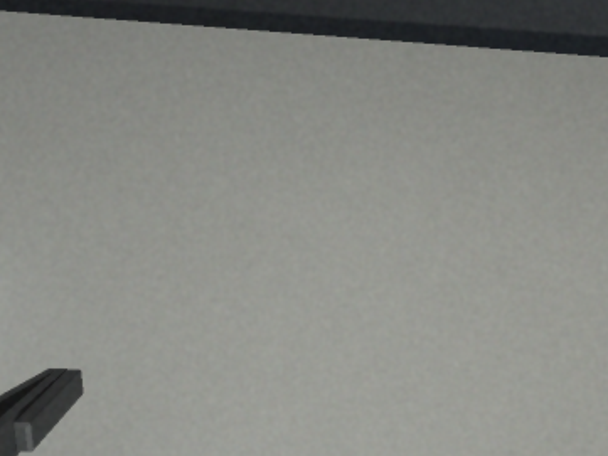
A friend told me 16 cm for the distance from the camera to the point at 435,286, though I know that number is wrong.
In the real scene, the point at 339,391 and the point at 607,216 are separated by 15.5 cm, point to point.
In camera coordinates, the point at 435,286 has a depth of 27.3 cm.
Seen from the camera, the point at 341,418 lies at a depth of 24.5 cm.
